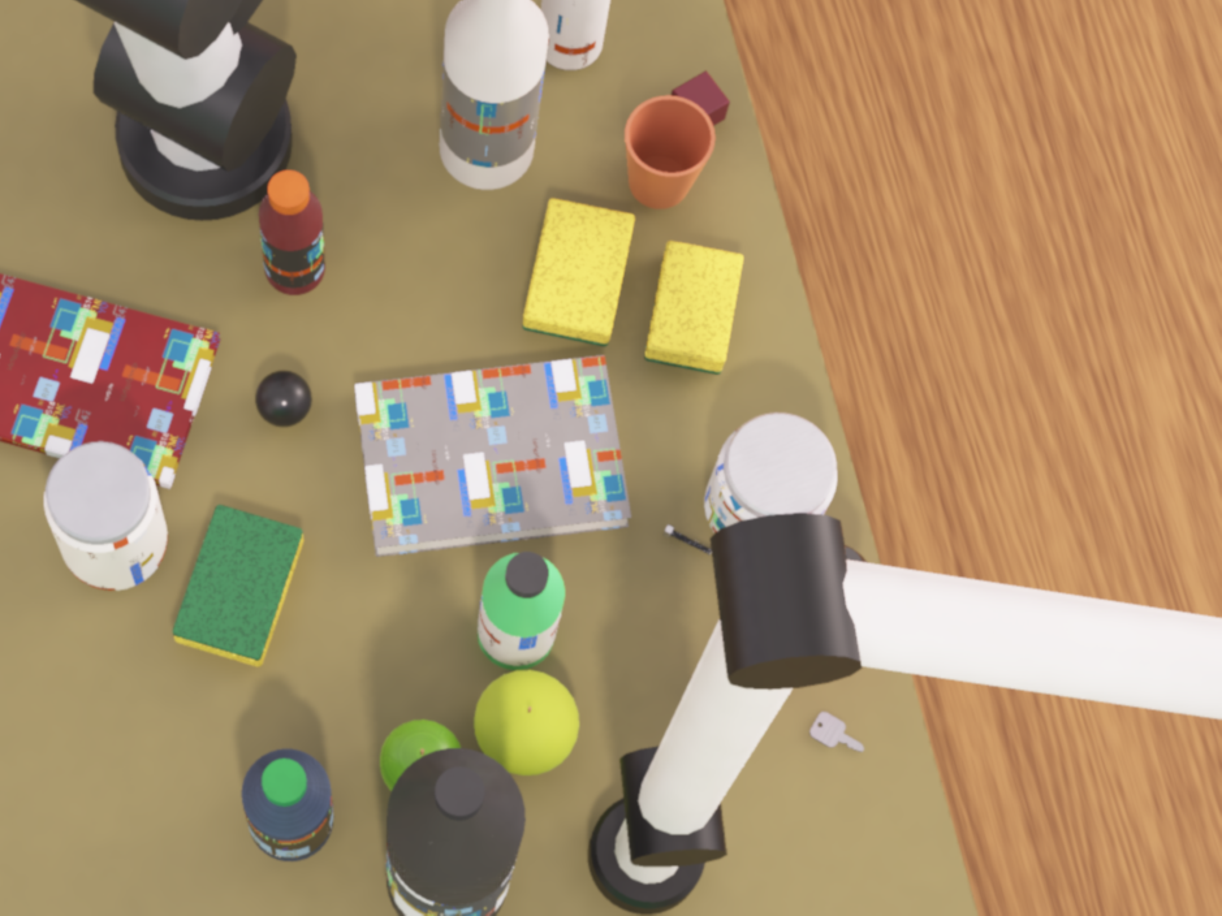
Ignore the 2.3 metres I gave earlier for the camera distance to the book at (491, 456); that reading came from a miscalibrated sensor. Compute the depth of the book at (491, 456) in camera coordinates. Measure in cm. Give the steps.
Actual size ≈ 19.4 cm
Edges: (364, 470), (617, 440)
Size in pixels = √((617 − 364)² + (470 − 440)²) = 255 px
Focal length ≈ 2480 px
Distance = focal length × actual size ÷ size in pixels = 2480 × 19.4 ÷ 255 = 188.7 cm
